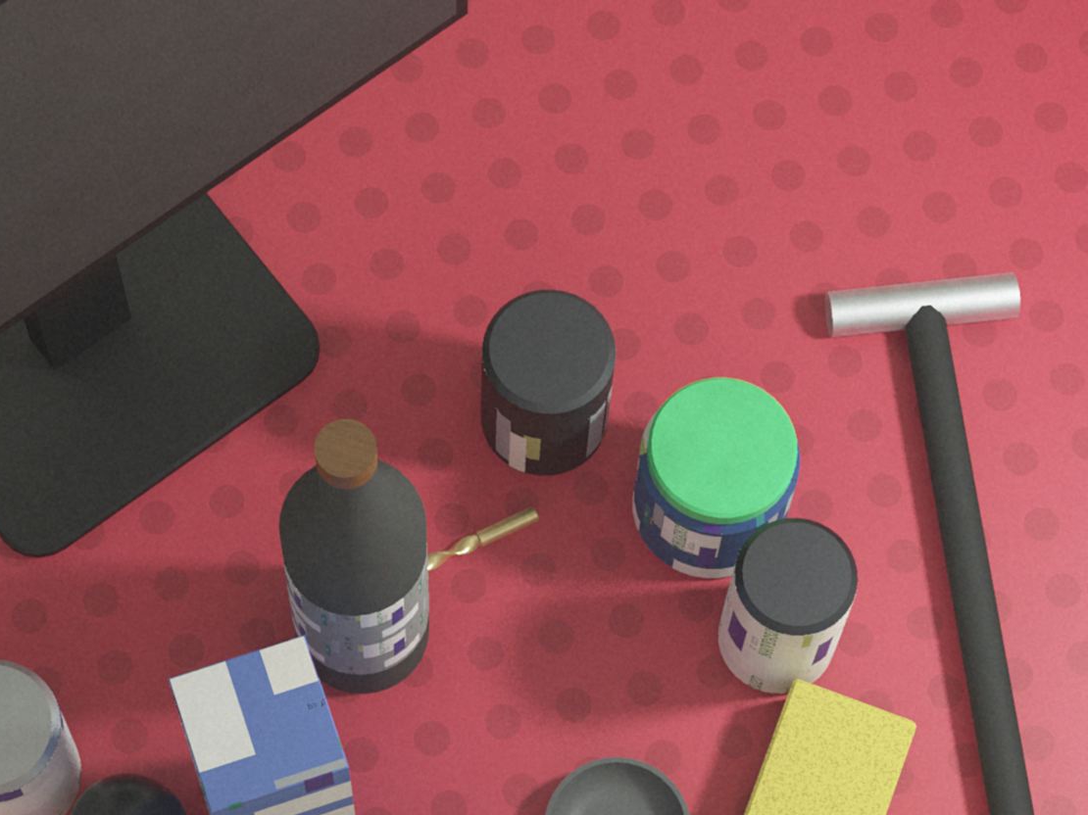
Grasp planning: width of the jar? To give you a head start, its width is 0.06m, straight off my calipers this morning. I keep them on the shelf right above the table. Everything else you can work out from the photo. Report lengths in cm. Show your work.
Physical span = 6.0 cm (given)
Answer: 6.0 cm
